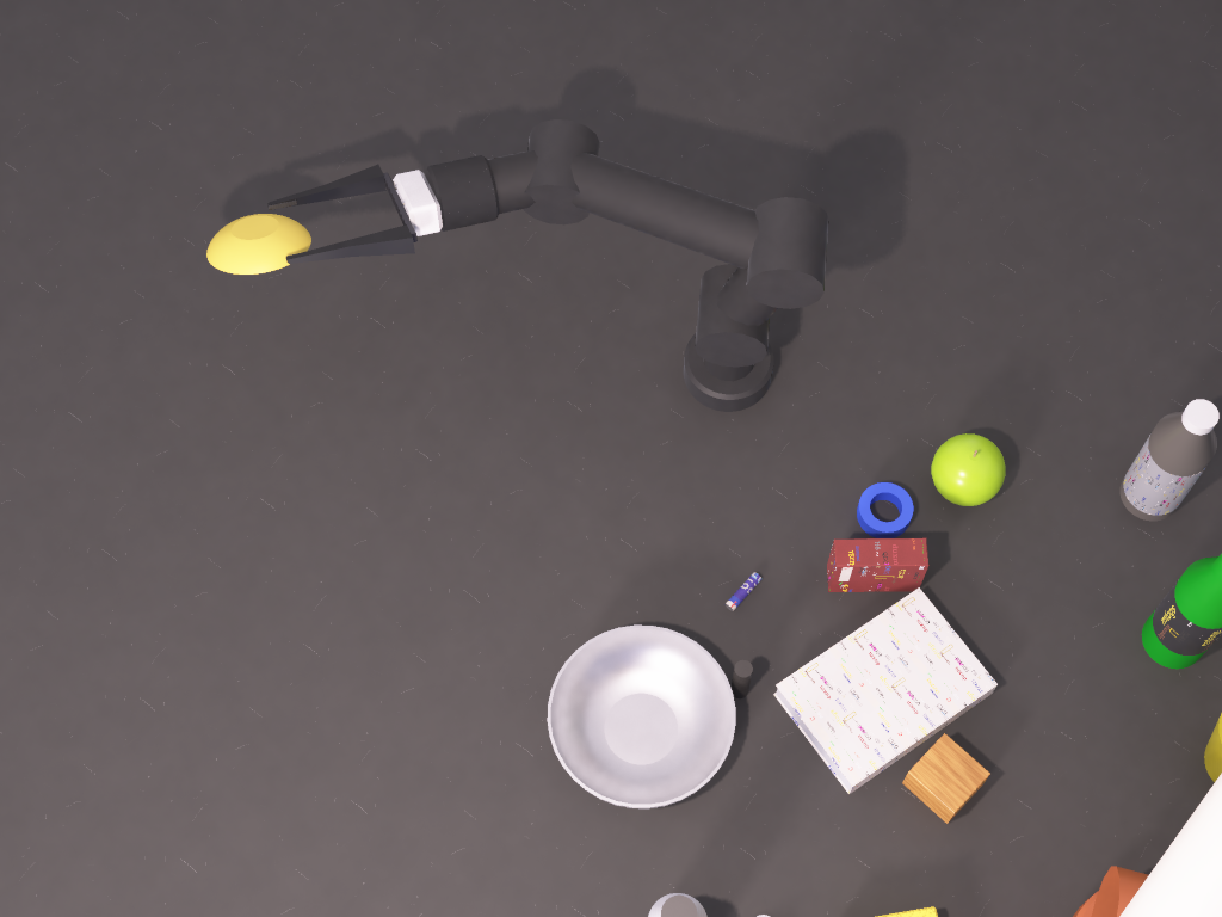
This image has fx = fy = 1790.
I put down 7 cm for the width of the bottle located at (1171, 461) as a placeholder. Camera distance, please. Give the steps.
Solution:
Actual size ~ 5.7 cm
Edge pixels: (1146, 441), (1198, 476)
Size in the image = sqrt((1198 - 1146)**2 + (476 - 441)**2) = 63 px
Depth = focal length * actual size / size in the image = 1790 * 5.7 / 63 = 162.0 cm
